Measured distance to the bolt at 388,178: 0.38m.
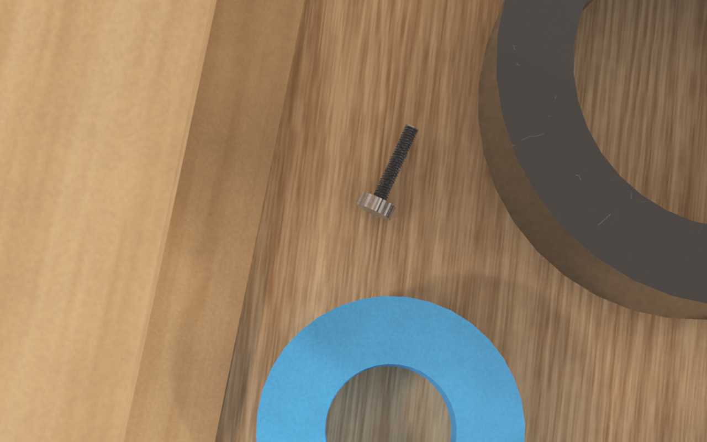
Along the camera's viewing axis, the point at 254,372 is 0.38m out.
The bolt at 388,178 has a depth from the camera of 0.38m.
